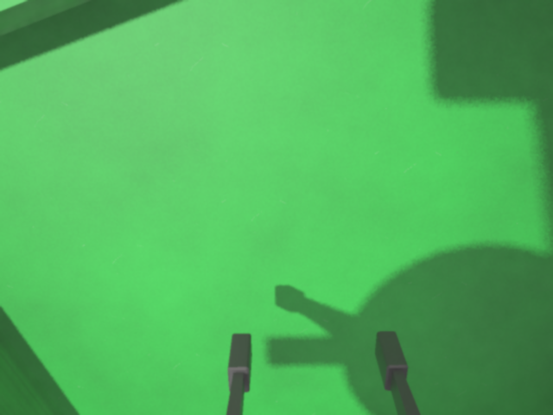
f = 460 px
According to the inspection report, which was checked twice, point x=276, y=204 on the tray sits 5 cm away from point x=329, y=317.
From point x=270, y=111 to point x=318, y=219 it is 4 cm.
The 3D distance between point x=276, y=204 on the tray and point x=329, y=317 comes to 5 cm.
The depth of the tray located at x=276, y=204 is 15 cm.
